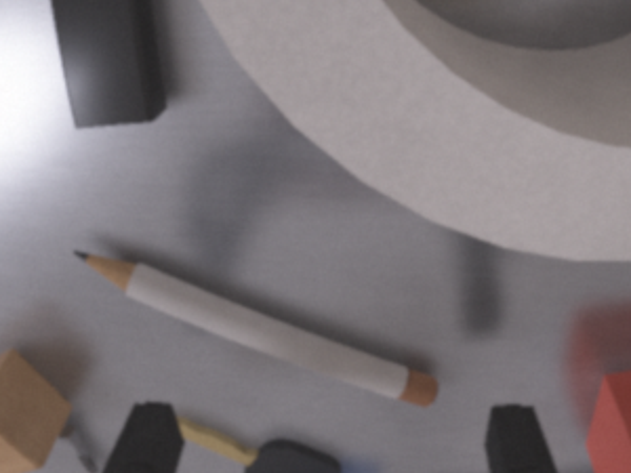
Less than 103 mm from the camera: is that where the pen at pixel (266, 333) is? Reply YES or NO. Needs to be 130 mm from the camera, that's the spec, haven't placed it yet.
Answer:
NO.
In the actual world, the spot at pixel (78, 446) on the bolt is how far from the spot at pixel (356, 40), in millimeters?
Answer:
Approx. 165 mm.
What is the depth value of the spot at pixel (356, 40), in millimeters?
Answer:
Approx. 52 mm.
